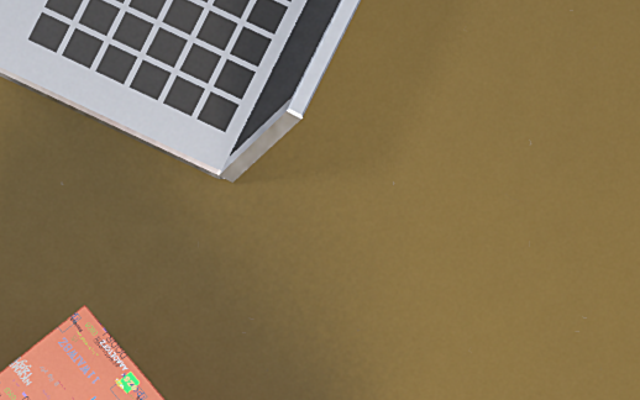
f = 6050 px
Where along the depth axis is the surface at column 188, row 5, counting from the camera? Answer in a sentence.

The surface at column 188, row 5 sits 3.07 m from the camera.

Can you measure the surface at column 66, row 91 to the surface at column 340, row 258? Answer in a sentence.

A string stretched from the surface at column 66, row 91 to the surface at column 340, row 258 would measure 0.16 m.

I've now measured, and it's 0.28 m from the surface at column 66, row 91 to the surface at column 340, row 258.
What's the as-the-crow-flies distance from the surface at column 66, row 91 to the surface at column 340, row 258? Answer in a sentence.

Measured point to point, the surface at column 66, row 91 and the surface at column 340, row 258 are 0.28 m apart.

